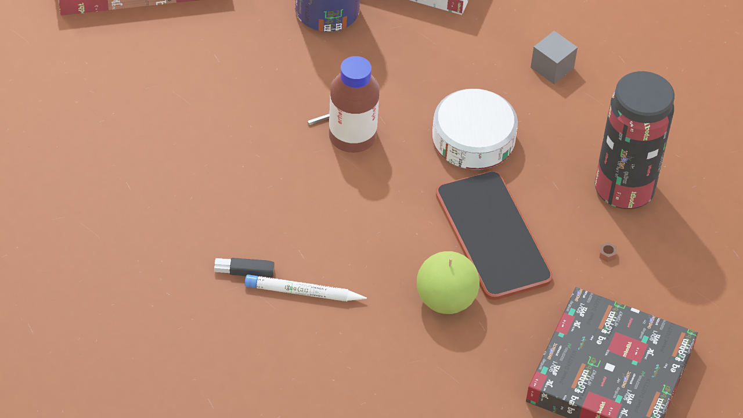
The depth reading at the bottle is 2.1 m.
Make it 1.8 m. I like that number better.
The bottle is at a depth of 2.1 m.
